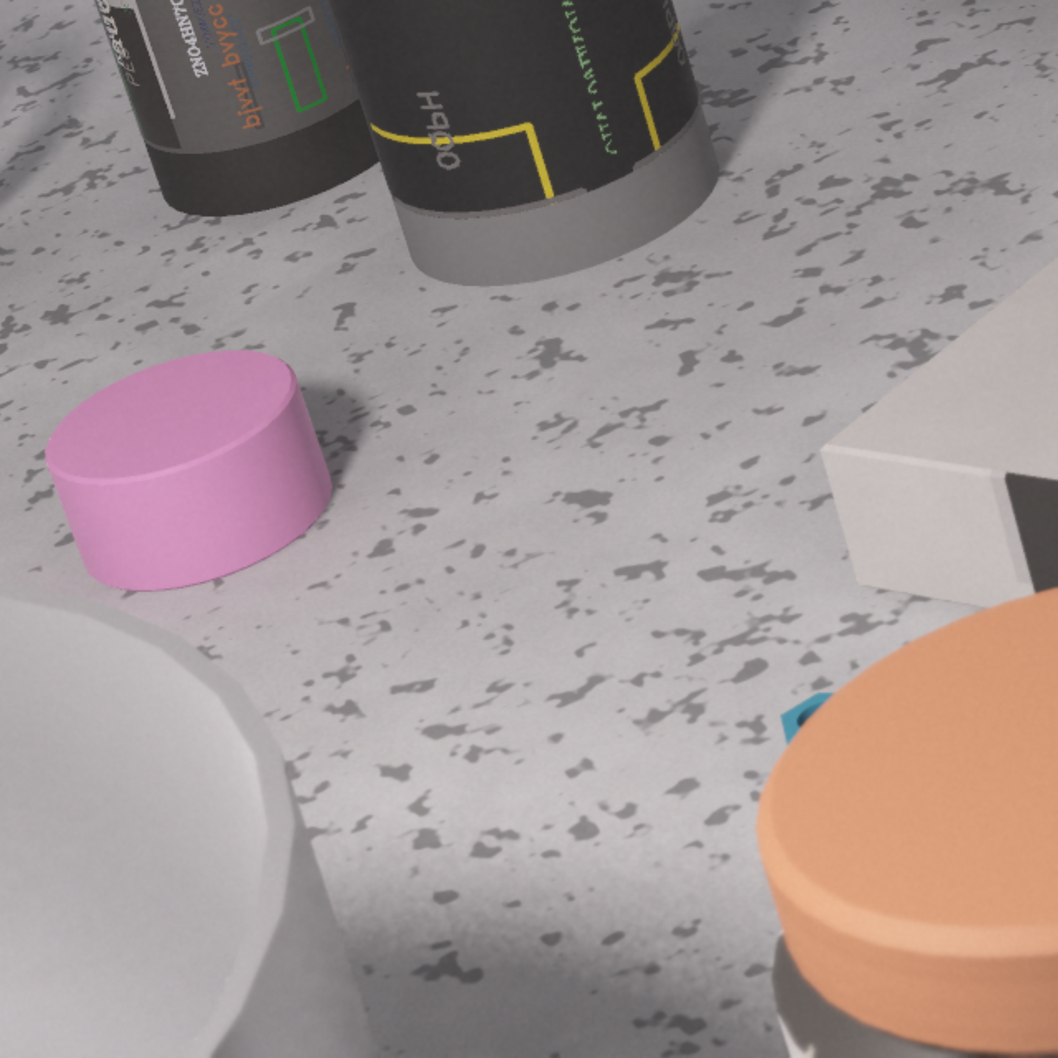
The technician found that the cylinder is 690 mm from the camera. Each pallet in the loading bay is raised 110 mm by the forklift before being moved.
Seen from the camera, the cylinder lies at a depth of 690 mm.
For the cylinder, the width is 40 mm.
